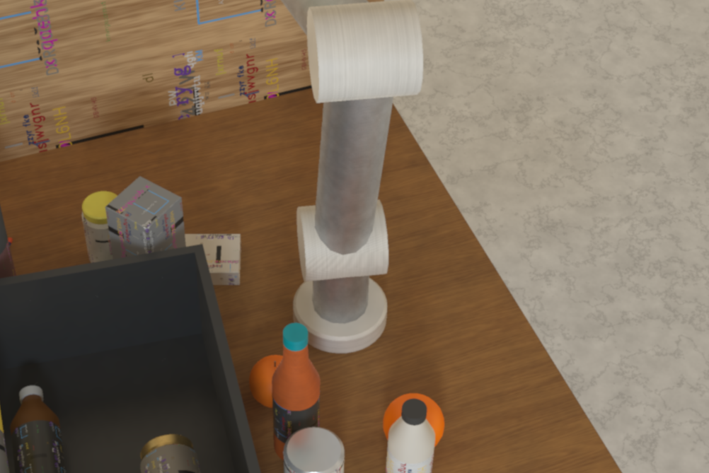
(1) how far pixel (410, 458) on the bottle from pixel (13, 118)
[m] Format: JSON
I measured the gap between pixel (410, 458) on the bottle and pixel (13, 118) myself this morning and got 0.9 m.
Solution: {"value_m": 0.9}
